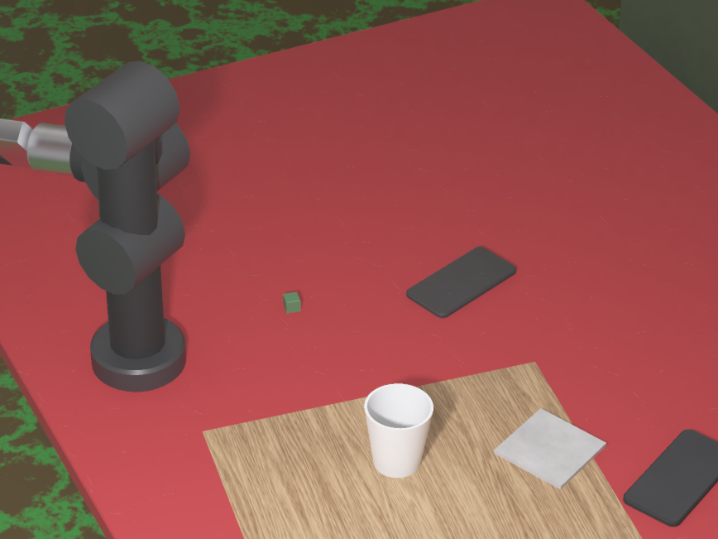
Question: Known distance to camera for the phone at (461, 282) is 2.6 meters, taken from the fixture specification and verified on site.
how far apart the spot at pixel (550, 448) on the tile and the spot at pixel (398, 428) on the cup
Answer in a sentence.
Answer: I get 0.2 meters.

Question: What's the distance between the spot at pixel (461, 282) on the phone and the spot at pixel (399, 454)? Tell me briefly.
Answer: Straight line: 0.4 meters.

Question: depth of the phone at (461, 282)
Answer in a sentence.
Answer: The depth is 2.6 meters.

